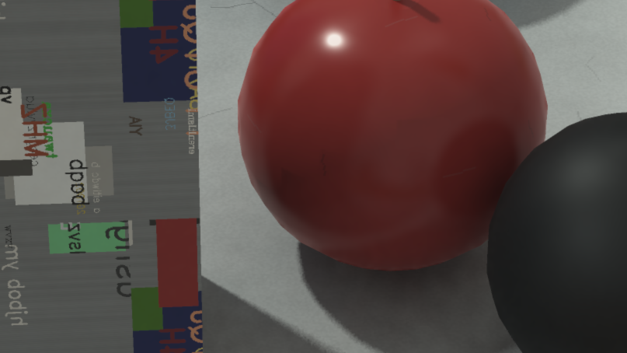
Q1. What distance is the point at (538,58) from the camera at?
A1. 607 mm

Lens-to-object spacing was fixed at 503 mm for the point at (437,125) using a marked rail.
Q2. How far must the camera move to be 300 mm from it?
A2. 203 mm

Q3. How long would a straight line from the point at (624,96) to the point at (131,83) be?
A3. 191 mm

